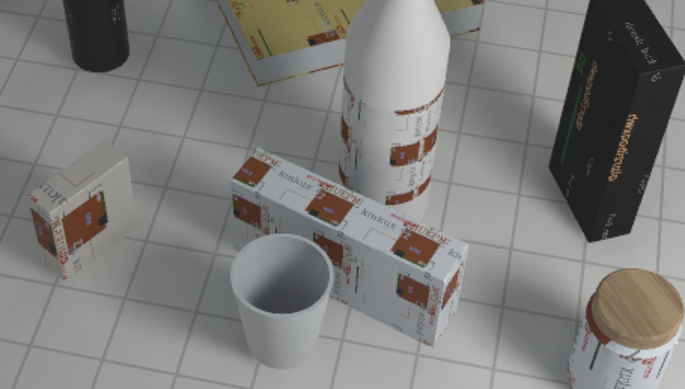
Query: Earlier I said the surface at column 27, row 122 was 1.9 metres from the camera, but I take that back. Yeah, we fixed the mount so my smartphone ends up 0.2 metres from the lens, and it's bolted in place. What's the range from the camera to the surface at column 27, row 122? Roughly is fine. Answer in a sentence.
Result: Its depth is about 1.14 metres.
